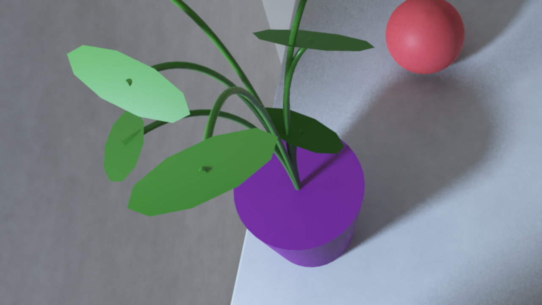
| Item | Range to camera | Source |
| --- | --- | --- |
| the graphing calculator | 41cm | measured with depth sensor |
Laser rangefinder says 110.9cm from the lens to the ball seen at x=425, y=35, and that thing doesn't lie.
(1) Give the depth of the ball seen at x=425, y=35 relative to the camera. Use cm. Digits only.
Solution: 110.9
